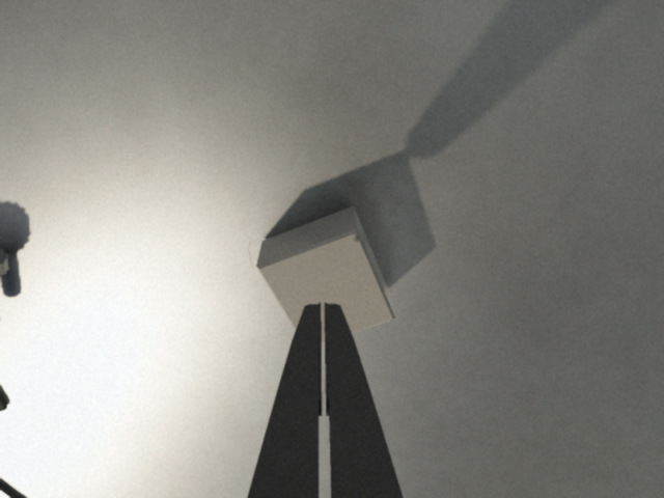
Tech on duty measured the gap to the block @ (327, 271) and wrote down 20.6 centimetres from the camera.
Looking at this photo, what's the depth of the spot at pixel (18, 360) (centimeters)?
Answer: 26.8 centimetres
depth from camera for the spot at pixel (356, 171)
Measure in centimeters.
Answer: 21 centimetres
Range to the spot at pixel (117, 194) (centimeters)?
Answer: 21.2 centimetres
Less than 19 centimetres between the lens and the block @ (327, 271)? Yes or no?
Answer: no
